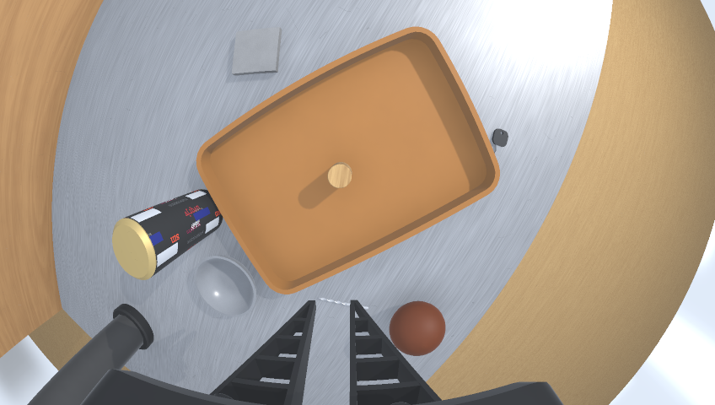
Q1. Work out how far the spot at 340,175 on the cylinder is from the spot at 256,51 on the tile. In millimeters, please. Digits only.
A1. 162

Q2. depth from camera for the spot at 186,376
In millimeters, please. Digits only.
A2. 354

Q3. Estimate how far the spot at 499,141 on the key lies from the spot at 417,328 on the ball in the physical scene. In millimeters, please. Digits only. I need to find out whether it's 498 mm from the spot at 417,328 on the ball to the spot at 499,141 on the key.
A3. 224

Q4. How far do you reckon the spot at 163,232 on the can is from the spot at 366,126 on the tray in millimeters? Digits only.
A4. 212

